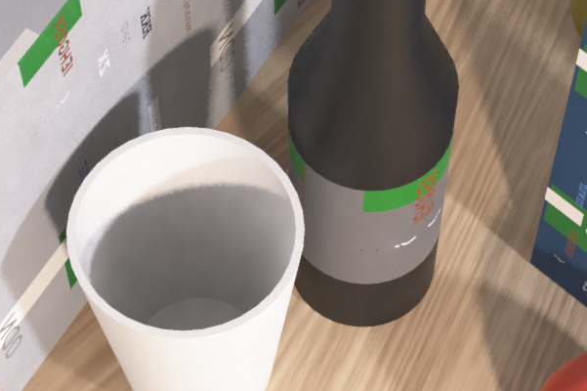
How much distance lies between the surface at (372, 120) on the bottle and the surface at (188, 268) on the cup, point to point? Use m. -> 0.145 meters
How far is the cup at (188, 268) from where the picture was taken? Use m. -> 0.796 meters
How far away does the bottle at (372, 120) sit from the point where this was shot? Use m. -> 0.676 meters
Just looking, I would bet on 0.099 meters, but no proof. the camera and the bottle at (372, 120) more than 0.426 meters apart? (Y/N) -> Y
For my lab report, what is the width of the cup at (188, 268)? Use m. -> 0.081 meters
